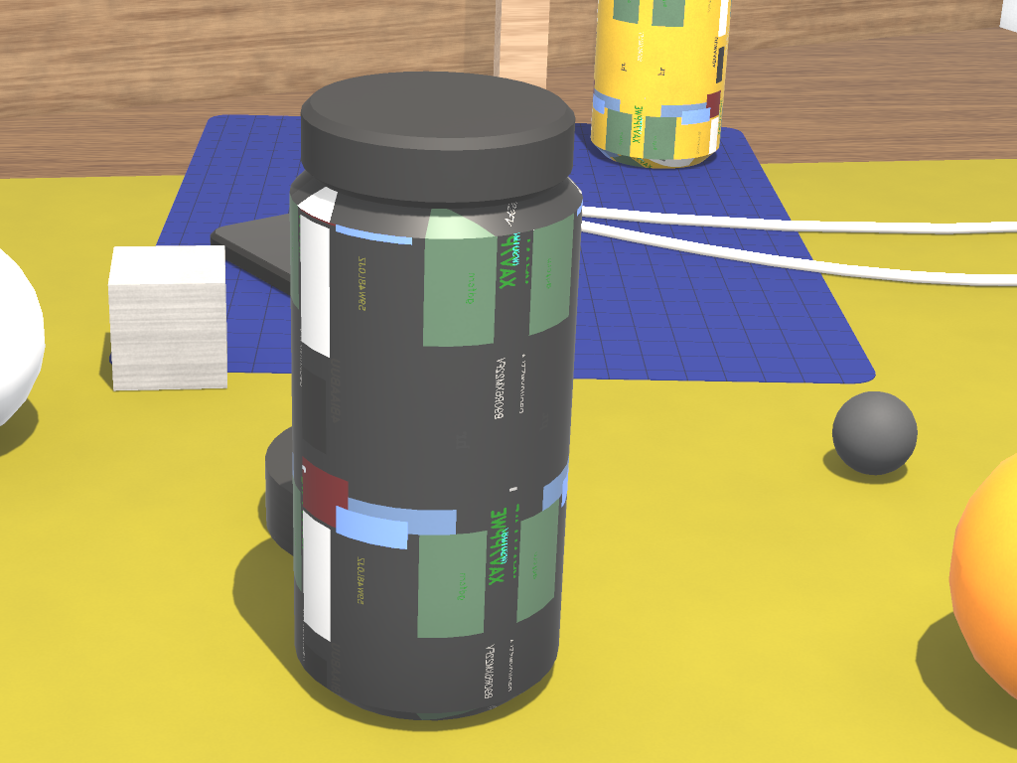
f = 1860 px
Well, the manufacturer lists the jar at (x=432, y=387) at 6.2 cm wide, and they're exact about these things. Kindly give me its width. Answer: 6.2 cm
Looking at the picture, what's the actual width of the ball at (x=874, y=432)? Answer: 2.5 cm
